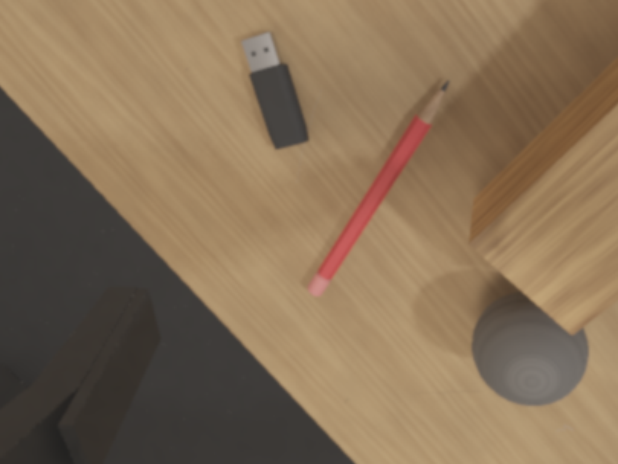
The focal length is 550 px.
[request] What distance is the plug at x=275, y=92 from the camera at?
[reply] 20.8 cm.
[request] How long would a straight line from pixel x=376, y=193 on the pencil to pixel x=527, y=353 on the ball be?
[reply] 8.1 cm.
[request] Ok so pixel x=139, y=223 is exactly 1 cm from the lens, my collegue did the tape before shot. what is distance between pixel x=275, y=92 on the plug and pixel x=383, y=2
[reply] 5.1 cm.
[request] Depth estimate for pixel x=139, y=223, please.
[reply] About 26.1 cm, going by the photo. Is 1 cm a typo?
